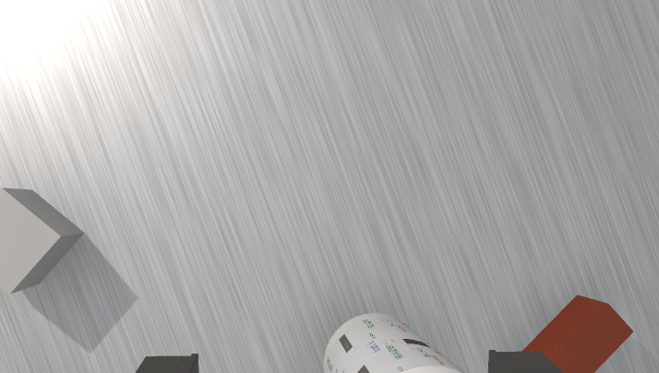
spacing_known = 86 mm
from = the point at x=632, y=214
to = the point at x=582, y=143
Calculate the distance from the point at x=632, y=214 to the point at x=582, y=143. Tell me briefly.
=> The stated value is 86 mm.
